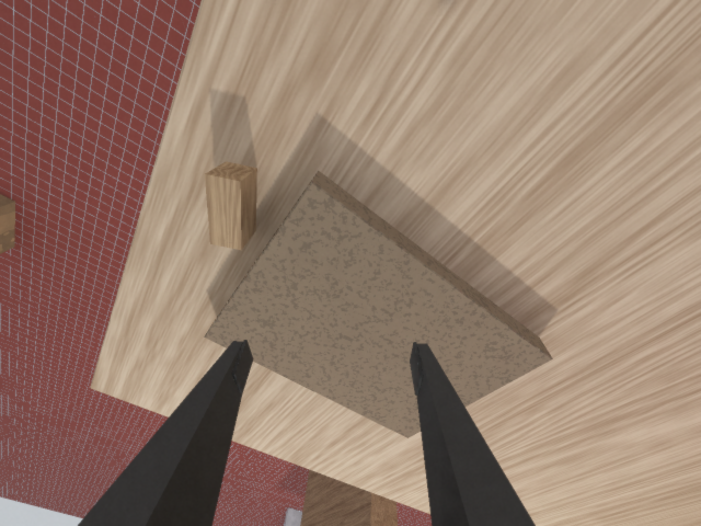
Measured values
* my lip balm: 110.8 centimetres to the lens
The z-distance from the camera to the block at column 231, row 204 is 16.6 centimetres.
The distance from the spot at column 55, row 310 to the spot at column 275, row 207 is 177.2 centimetres.
